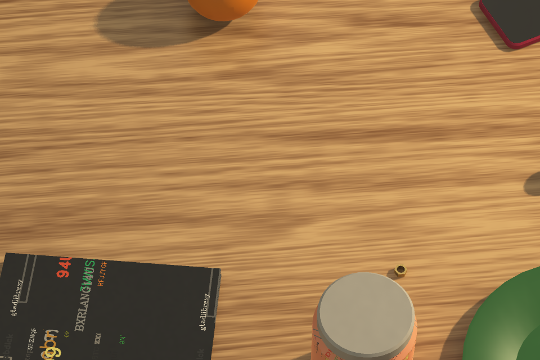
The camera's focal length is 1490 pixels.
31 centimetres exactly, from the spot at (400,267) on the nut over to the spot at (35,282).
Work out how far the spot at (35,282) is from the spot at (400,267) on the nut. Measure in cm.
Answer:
31 centimetres
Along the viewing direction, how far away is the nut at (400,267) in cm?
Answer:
about 127.1 centimetres
